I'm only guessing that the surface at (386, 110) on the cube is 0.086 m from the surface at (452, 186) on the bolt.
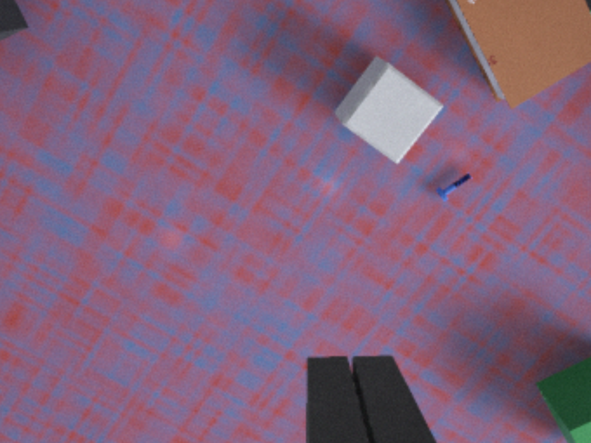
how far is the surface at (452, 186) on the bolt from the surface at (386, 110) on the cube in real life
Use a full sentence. A string stretched from the surface at (386, 110) on the cube to the surface at (452, 186) on the bolt would measure 0.062 m.
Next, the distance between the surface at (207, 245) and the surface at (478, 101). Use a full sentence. Taking depth into account, the surface at (207, 245) and the surface at (478, 101) are 0.147 m apart.
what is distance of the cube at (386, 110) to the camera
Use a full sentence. The z-distance from the camera to the cube at (386, 110) is 0.291 m.
